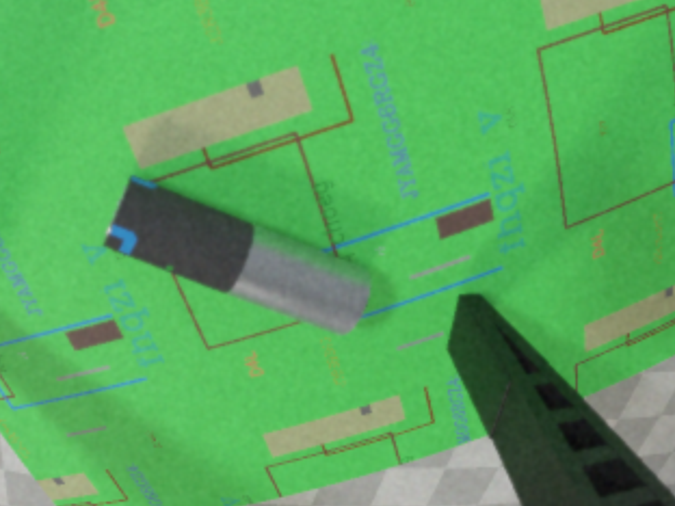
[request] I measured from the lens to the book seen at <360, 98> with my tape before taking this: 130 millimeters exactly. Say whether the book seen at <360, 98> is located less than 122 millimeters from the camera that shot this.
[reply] no
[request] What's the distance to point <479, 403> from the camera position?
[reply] 139 millimeters
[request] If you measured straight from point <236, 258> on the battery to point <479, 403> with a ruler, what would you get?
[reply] 62 millimeters
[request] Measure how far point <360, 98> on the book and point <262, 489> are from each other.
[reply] 117 millimeters
